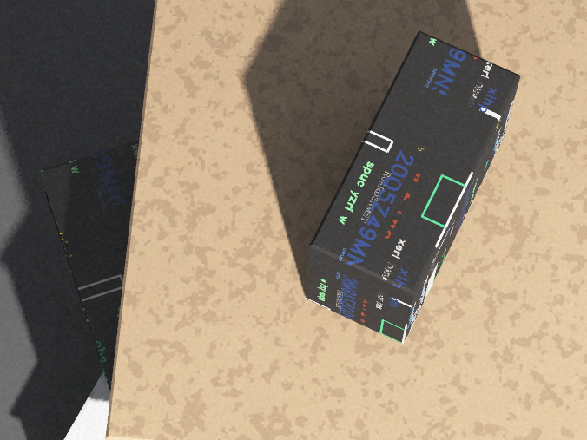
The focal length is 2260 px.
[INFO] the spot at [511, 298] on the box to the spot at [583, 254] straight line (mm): 24
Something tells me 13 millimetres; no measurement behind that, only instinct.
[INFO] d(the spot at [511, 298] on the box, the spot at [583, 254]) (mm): 24
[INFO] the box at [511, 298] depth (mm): 617
